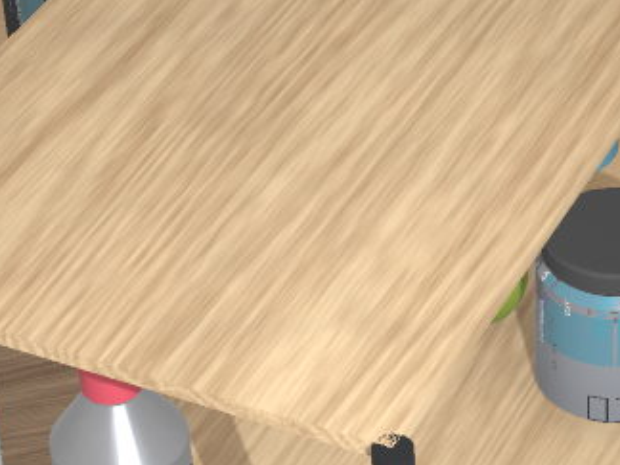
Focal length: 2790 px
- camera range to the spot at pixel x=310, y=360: 112 cm
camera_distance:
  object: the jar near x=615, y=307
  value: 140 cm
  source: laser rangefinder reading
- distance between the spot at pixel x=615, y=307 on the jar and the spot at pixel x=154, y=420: 25.5 cm
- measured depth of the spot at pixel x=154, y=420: 129.2 cm
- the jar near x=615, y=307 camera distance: 140 cm
